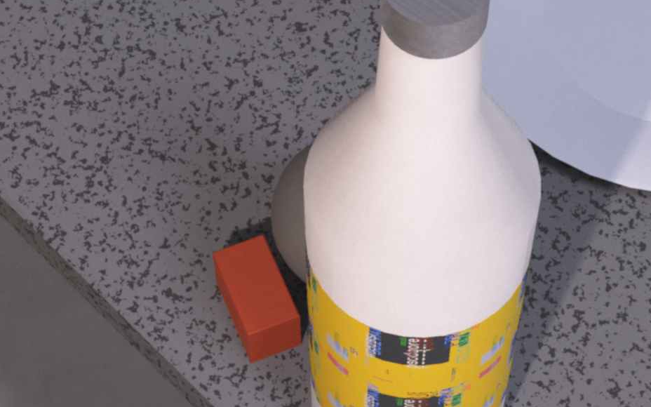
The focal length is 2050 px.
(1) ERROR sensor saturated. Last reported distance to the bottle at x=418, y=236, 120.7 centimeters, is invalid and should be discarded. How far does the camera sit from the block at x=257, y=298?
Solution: 81.1 centimeters
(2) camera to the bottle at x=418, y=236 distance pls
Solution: 62.5 centimeters
